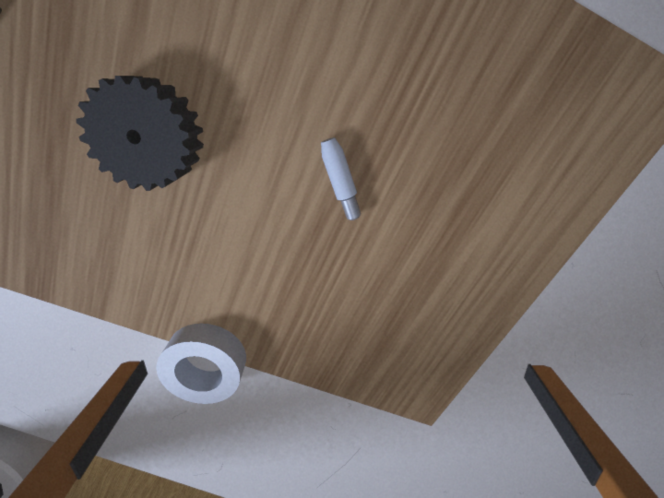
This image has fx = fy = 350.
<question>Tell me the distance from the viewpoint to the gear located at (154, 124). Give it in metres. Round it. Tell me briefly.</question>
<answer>About 0.17 meters from the camera.</answer>
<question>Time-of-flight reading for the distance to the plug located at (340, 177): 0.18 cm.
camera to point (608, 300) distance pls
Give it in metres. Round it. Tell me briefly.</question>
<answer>Depth: 0.23 meters.</answer>
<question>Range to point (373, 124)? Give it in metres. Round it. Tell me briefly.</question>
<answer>Estimated at 0.18 meters.</answer>
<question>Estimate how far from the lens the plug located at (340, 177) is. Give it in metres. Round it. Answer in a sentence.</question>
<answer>About 0.18 meters, going by the photo. Is 0.18 cm a typo?</answer>
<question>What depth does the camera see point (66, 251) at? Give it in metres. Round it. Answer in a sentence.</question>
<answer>I'd estimate 0.22 meters.</answer>
